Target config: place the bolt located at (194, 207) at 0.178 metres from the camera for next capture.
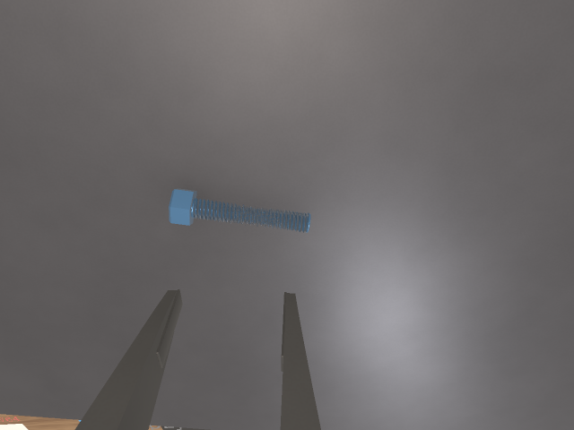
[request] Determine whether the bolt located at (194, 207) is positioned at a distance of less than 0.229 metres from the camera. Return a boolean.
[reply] True
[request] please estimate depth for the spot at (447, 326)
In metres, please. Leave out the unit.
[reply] 0.249
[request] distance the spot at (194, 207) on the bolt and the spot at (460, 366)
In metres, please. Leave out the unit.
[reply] 0.206
